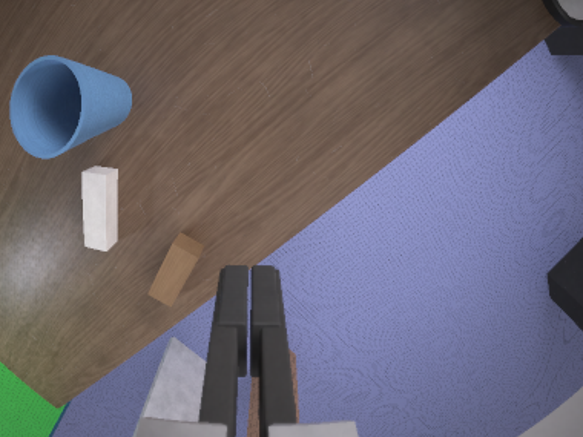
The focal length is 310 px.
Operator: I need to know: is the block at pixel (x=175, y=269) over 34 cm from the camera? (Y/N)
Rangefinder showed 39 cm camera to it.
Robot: Y.
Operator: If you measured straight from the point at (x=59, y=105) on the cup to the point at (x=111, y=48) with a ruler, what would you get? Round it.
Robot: 10 cm.
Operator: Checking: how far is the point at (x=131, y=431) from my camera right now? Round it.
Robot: 259 cm.
